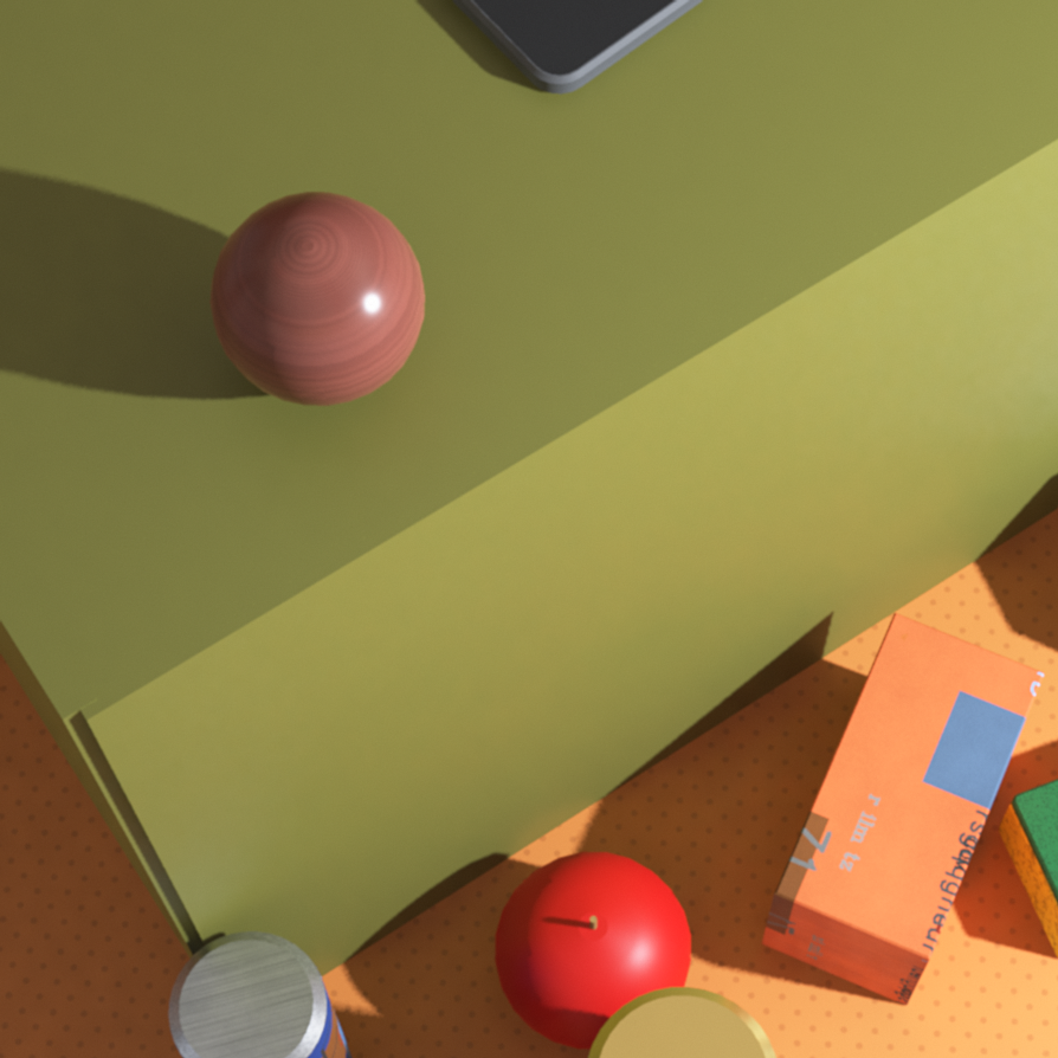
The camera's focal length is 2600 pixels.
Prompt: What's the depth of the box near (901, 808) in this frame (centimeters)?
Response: 96.1 cm

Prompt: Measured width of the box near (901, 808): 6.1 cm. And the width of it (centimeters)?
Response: 6.1 cm

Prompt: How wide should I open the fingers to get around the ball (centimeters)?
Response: 5.6 cm

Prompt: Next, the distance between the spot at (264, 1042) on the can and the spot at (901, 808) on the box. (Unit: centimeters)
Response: 25.4 cm

